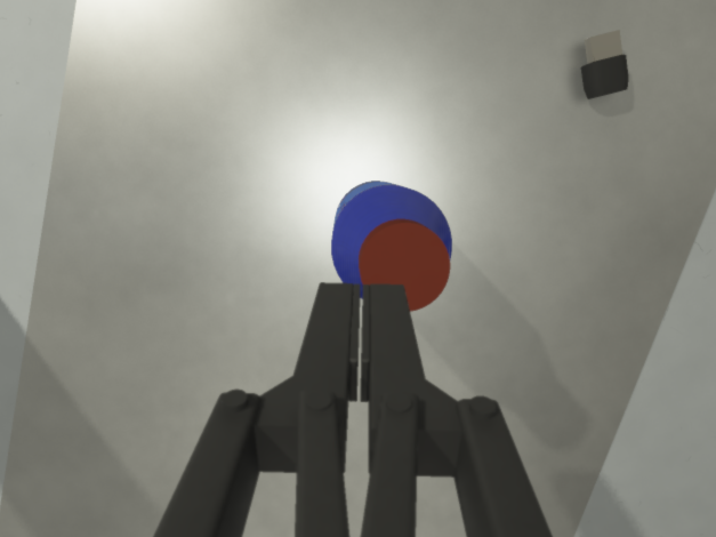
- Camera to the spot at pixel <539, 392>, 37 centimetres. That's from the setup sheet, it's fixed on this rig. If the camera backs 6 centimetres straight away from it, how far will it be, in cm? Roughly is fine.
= 43
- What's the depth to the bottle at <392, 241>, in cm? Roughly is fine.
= 18
